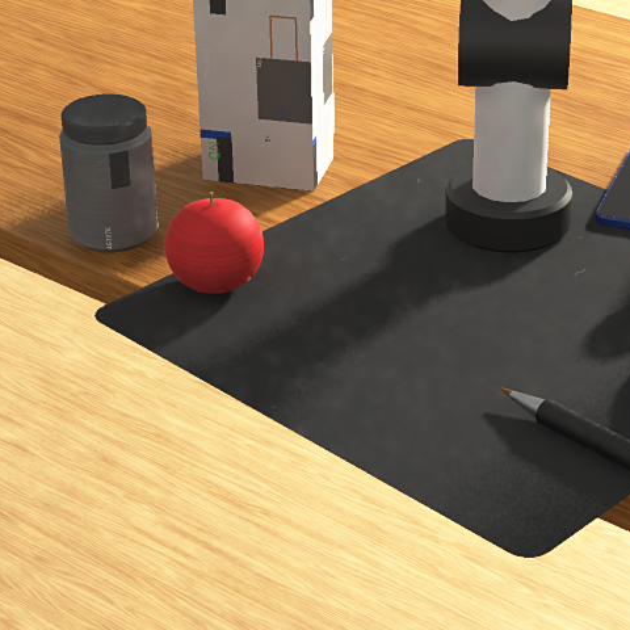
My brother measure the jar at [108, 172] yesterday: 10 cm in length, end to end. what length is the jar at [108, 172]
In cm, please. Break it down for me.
Actual size = 10.0 cm, as given
No estimate is needed, so the answer is 10.0 cm.
